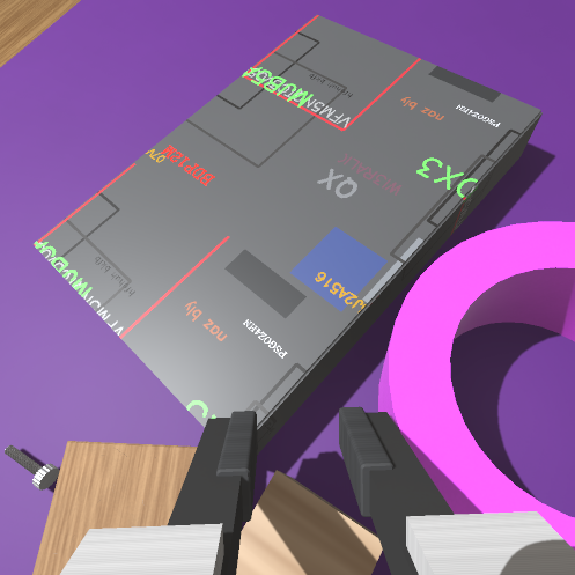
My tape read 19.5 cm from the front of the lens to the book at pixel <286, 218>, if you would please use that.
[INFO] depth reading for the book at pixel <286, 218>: 19.5 cm.
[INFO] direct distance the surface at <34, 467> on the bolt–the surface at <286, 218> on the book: 15.3 cm.
